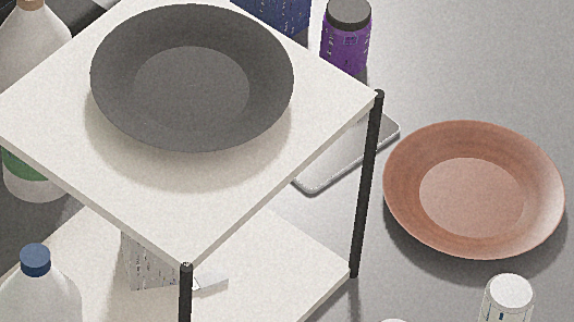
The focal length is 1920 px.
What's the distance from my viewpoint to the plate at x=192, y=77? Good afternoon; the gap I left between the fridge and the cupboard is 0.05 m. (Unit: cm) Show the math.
Actual size: about 21.0 cm
Opposite edges: (89, 78), (293, 78)
Size in pixels = 293 - 89 = 204 px
Distance = focal length * actual size / size in pixels = 1920 * 21.0 / 204 = 197.6 cm
